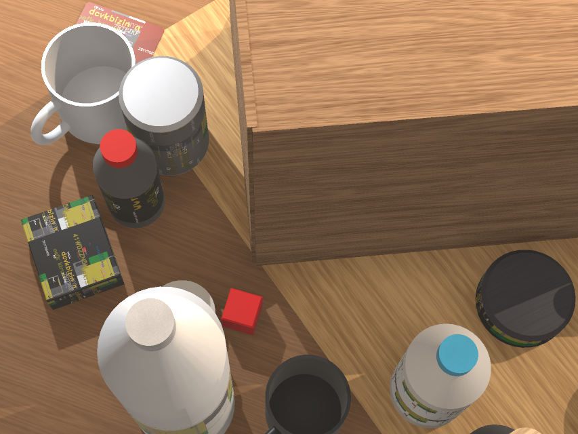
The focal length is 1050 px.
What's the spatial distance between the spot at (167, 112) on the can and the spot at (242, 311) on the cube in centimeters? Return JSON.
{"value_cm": 18.8}
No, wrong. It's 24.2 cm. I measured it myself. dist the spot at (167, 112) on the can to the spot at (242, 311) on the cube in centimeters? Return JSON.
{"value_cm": 24.2}
